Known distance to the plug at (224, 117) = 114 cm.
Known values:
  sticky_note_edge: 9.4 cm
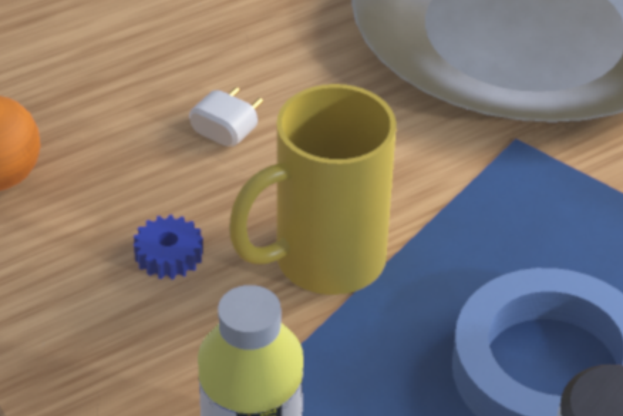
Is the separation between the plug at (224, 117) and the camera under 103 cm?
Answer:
No
